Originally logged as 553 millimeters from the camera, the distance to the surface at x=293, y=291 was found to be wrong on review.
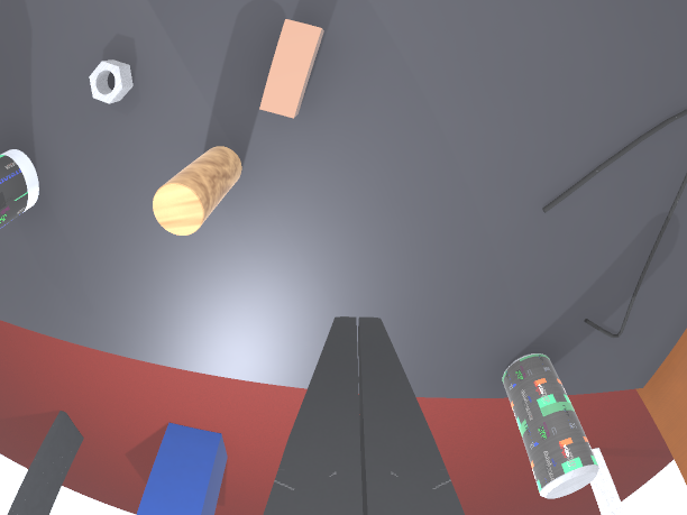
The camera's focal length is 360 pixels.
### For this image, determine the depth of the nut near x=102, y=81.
183 millimeters

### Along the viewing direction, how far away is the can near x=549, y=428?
238 millimeters

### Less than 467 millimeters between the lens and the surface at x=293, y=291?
yes

